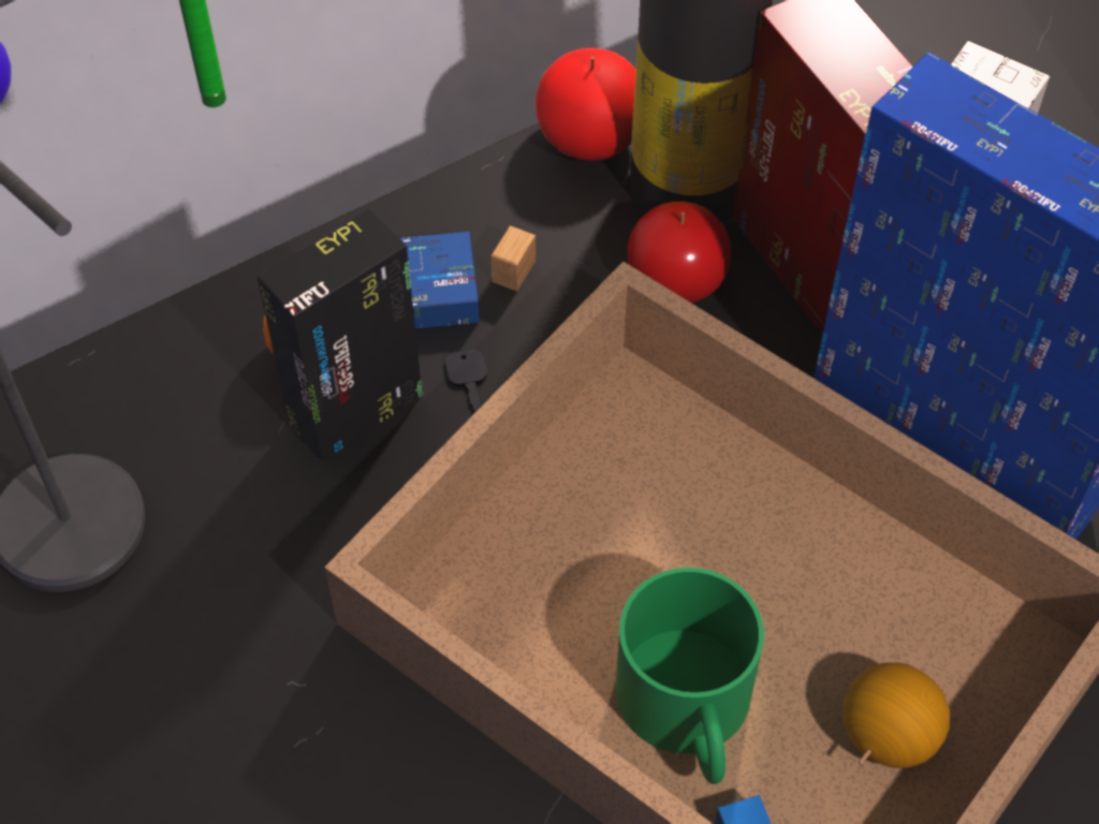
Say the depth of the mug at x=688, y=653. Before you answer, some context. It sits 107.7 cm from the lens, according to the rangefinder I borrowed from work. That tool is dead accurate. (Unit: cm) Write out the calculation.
Depth ≈ 107.7 cm (given)
There's nothing to calculate: the depth is 107.7 cm.
